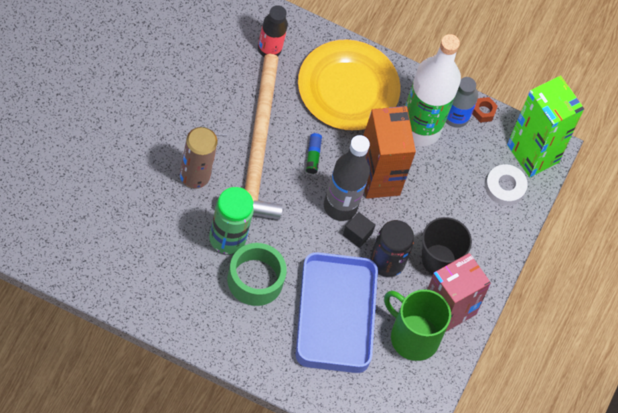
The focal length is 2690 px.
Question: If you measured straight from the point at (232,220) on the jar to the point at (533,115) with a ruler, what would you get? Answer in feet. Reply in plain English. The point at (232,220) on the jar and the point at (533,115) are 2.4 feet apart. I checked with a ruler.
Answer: Between the point at (232,220) on the jar and the point at (533,115), the distance is 2.4 feet.

